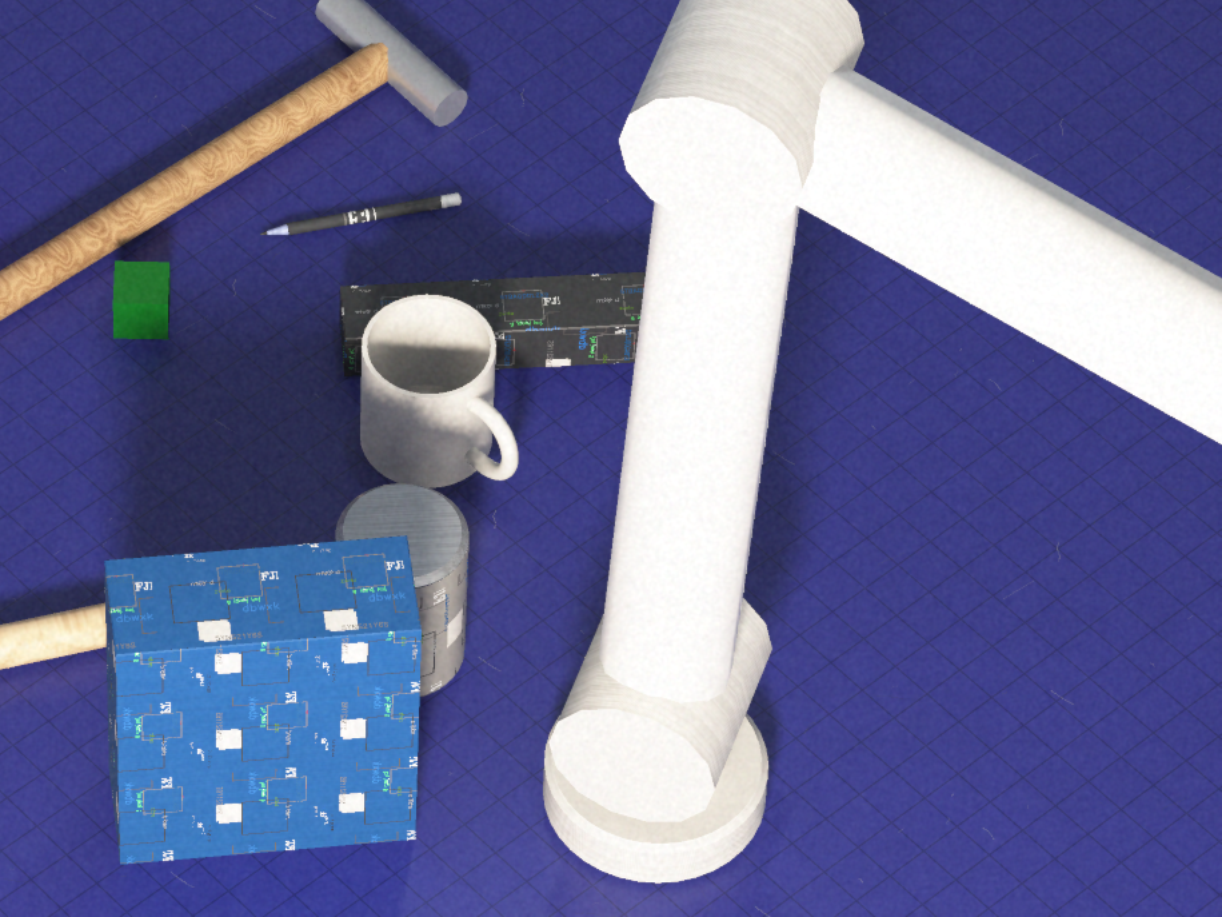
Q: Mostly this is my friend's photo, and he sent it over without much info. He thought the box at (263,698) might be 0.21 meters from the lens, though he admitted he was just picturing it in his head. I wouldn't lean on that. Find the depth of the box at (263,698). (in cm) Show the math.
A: Real span ≈ 16.9 cm
Edge pixels: (108, 712), (419, 687)
Span in the image = √((419 − 108)² + (712 − 687)²) = 312 px
Focal length ≈ 7710 px
Distance = focal length × real span ÷ span in the image = 7710 × 16.9 ÷ 312 = 417.6 cm
